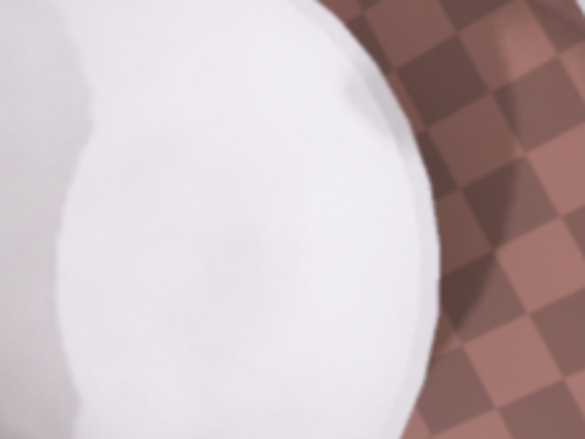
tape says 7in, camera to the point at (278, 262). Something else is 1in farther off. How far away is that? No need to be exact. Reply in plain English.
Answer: That comes to 8in.
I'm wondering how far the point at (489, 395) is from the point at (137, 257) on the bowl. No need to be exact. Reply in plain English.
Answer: I get 3in.
